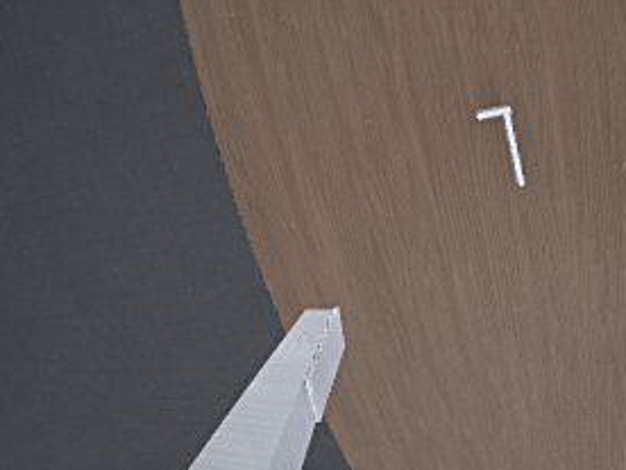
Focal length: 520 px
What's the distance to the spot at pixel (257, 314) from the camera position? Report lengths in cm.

The spot at pixel (257, 314) sits about 125.9 centimeters away.

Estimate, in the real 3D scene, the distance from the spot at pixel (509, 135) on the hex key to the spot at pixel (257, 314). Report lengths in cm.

About 100.5 centimeters.

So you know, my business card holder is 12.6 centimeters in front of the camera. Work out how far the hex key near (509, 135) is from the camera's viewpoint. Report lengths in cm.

32.6 centimeters.

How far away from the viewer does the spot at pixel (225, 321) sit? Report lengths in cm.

Around 129.8 centimeters.

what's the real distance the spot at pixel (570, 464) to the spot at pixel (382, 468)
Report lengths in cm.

About 19.6 centimeters.

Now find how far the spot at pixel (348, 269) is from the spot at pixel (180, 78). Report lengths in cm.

79.7 centimeters

